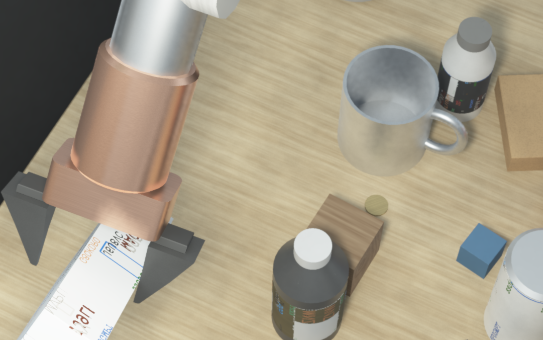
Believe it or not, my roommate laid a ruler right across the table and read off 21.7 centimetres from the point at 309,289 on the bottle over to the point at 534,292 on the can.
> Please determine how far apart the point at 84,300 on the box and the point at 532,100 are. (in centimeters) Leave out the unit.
74
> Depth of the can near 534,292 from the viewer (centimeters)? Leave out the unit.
126.9
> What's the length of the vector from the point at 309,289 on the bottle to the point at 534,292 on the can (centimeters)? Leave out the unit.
21.7
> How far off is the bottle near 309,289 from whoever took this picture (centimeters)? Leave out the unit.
129
